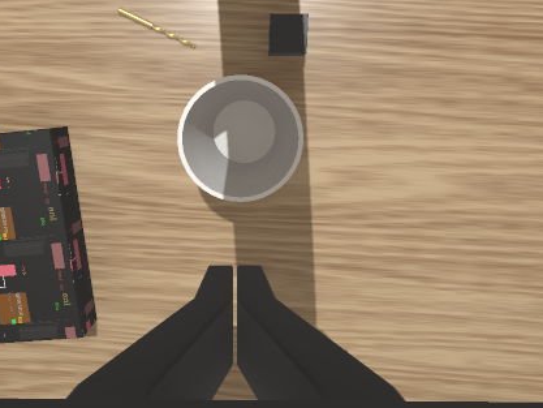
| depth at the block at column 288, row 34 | 38.9 centimeters |
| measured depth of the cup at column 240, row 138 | 42.5 centimeters |
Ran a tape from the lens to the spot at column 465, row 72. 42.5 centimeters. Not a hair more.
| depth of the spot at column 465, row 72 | 42.5 centimeters |
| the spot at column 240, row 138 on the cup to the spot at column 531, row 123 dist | 22.6 centimeters |
